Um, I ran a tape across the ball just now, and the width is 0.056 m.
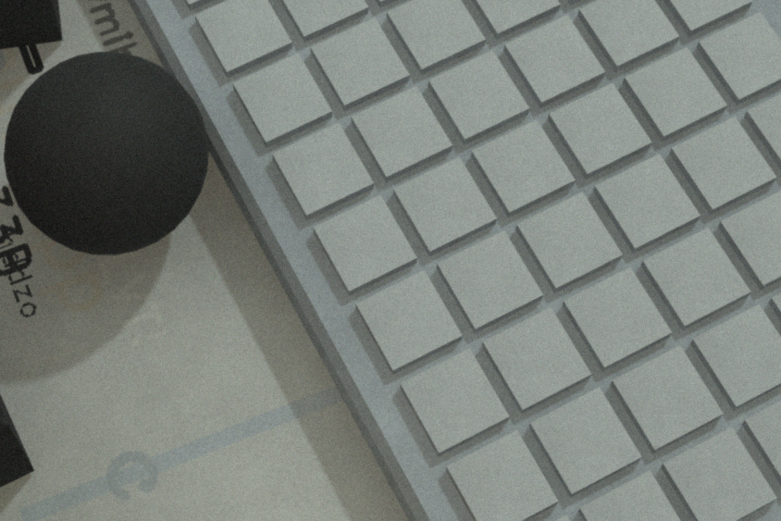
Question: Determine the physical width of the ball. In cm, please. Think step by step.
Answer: Physical size ≈ 5.6 cm (your figure)
No estimate is needed, so the answer is 5.6 cm.
